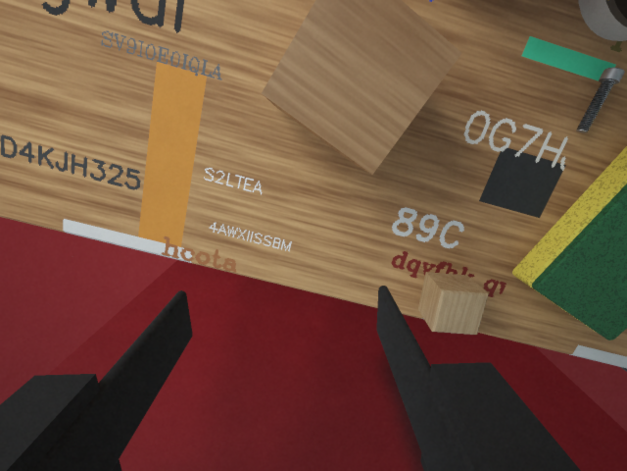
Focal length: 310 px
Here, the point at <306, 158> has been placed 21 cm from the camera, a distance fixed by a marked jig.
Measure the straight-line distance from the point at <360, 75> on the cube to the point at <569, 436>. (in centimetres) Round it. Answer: 83 cm
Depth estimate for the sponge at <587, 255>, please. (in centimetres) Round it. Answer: 20 cm
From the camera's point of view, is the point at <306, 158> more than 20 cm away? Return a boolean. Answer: true
